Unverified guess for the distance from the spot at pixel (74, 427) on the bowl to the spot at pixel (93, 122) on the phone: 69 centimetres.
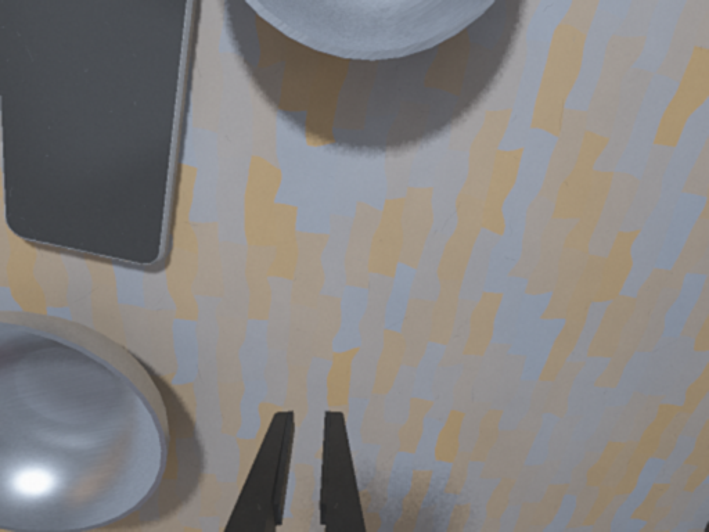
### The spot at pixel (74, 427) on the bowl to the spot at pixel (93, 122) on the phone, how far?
around 19.4 centimetres

